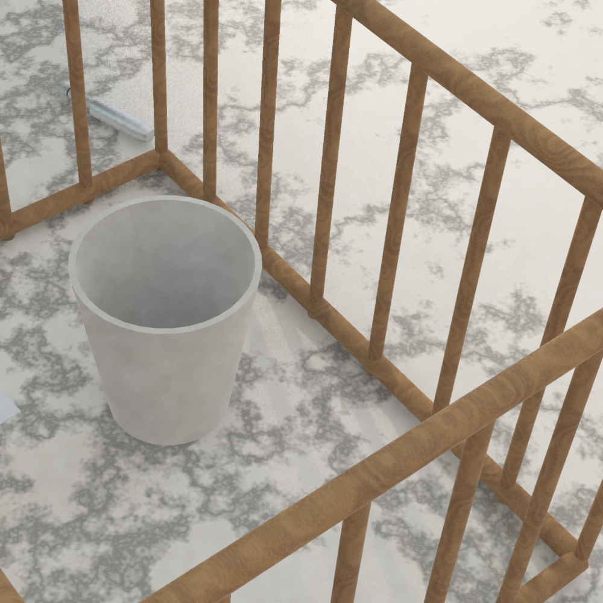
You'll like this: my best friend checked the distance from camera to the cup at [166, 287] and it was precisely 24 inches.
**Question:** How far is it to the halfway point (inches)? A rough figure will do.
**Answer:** 12 inches

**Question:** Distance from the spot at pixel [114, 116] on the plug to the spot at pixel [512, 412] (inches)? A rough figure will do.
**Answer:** about 11 inches

